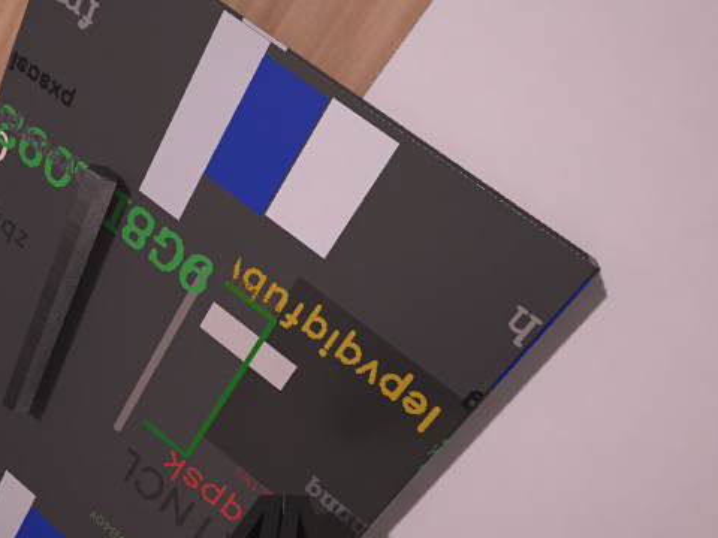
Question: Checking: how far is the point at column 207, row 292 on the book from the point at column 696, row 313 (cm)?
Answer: About 10 cm.

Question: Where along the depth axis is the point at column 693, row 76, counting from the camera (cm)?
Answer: About 10.3 cm.

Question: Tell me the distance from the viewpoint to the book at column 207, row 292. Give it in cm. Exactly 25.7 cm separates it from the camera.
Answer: 25.7 cm.

